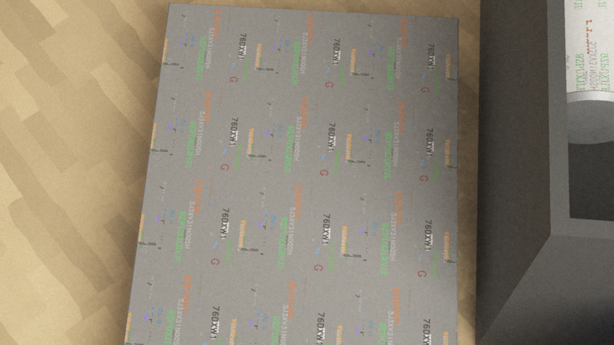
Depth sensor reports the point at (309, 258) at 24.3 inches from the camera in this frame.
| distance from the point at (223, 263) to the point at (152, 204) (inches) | 2.3 |
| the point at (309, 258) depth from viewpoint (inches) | 24.3 |
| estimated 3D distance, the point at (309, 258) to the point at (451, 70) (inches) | 6.3 |
